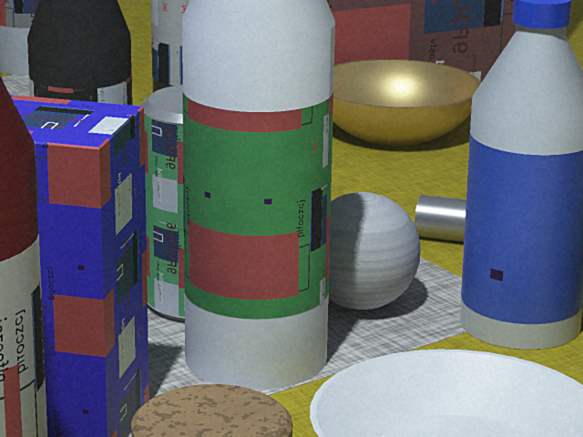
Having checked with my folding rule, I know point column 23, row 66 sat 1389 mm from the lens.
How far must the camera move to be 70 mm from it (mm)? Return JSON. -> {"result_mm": 1319}
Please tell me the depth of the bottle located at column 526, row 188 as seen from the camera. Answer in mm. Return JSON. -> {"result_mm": 890}
